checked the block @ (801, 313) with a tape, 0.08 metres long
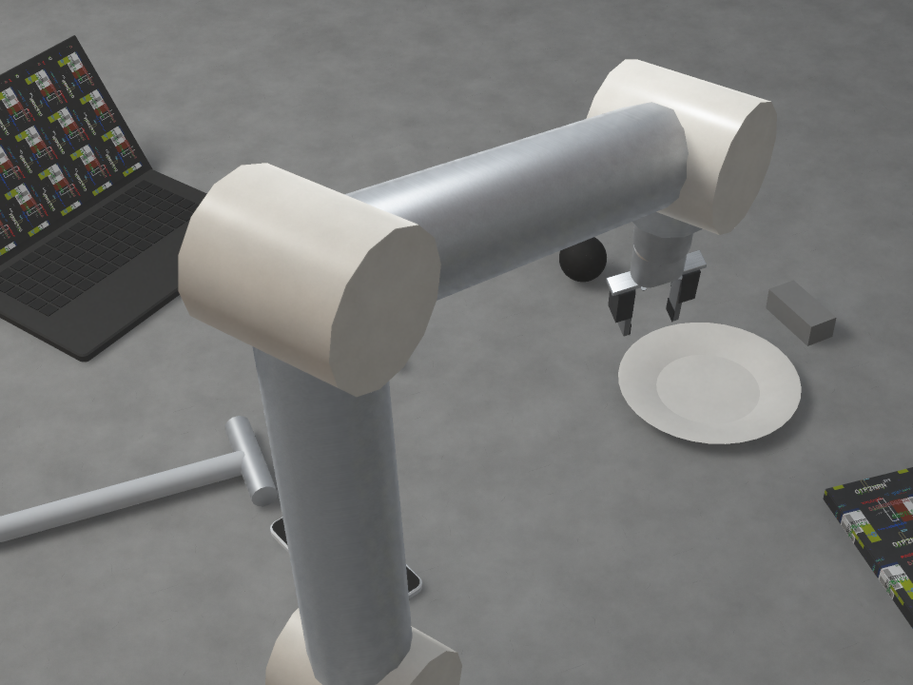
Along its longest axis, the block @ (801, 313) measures 0.08 metres.
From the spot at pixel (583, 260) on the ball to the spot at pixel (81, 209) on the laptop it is 0.61 metres.
